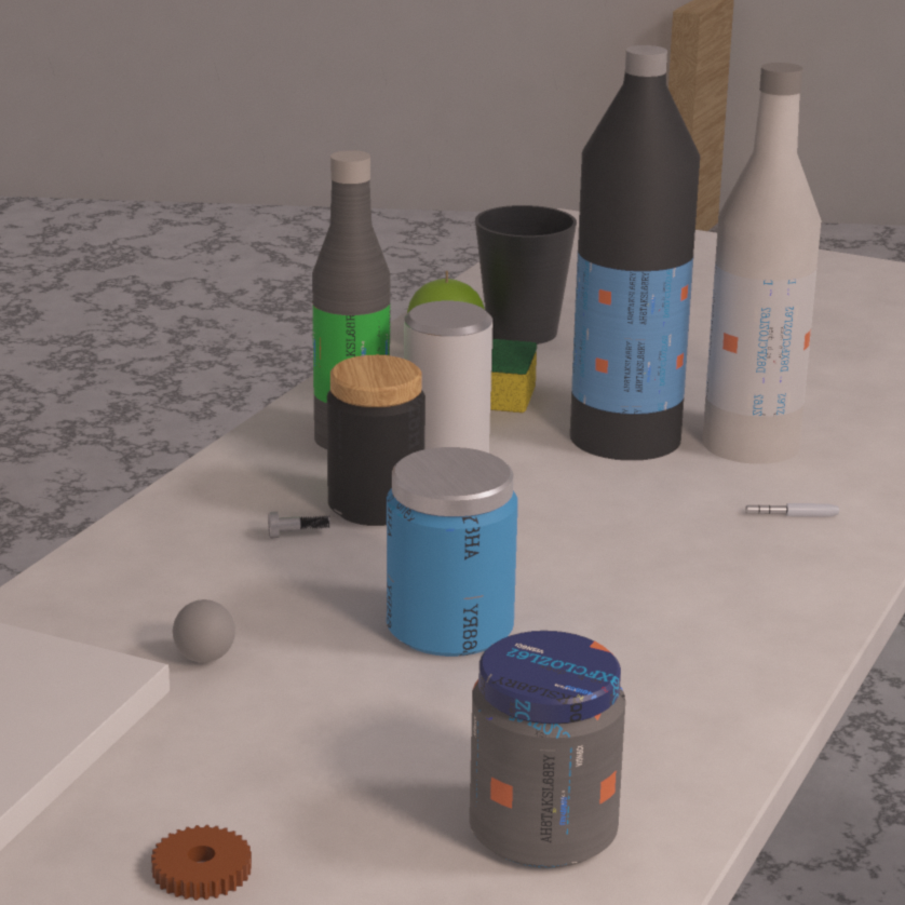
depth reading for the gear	1074 mm.
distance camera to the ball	1266 mm.
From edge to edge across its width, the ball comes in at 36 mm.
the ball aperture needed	36 mm.
